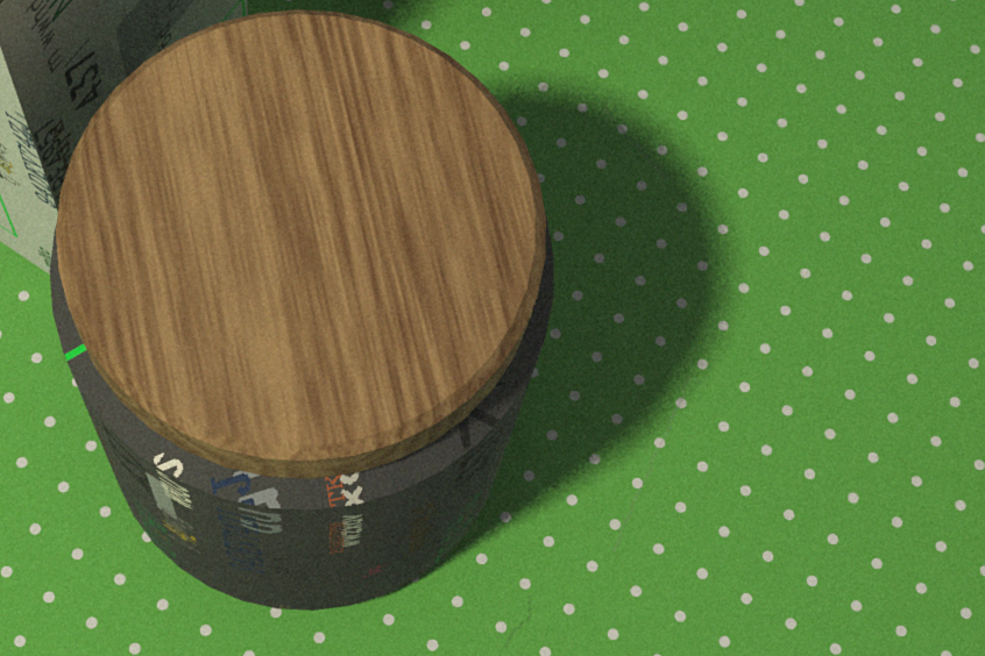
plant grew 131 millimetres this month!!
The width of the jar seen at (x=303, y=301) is 84 millimetres.
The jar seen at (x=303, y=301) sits 291 millimetres from the camera.
